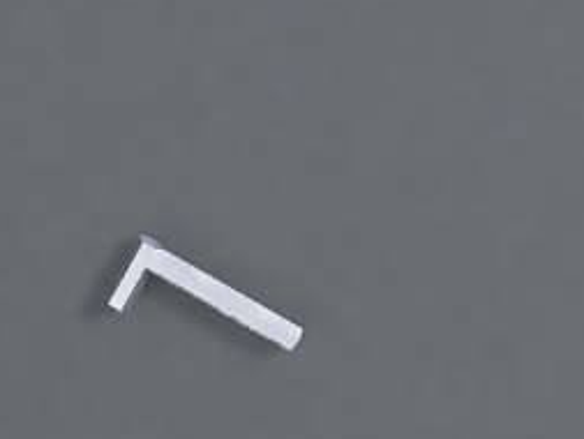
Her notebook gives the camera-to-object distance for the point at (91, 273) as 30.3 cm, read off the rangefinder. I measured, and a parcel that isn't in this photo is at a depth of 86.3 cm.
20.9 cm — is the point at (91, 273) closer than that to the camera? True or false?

false

